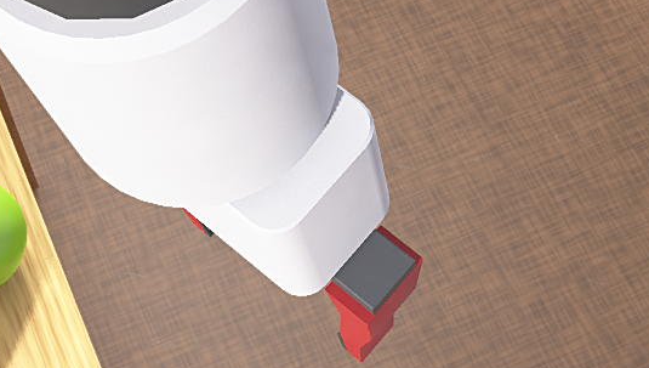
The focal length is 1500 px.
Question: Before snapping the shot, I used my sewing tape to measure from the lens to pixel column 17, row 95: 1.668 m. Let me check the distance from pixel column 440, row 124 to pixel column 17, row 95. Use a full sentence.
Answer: The direct distance between pixel column 440, row 124 and pixel column 17, row 95 works out to 0.47 m.

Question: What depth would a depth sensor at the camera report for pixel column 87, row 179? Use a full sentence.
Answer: Relative to the camera, pixel column 87, row 179 sits at a depth of 1.619 m.

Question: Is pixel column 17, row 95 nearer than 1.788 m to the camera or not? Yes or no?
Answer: Yes

